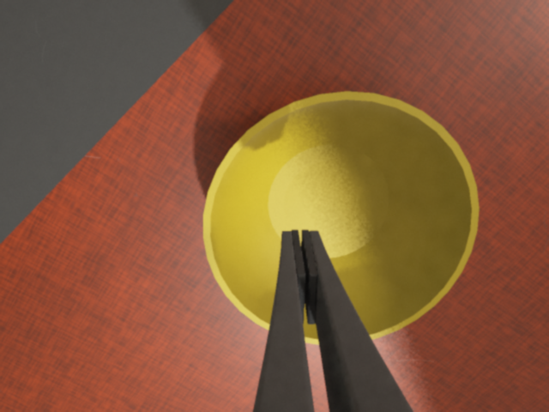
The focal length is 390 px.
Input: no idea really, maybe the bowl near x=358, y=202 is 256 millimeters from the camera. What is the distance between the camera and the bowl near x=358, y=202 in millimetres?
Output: 201
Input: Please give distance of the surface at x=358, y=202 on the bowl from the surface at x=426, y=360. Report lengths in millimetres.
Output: 117
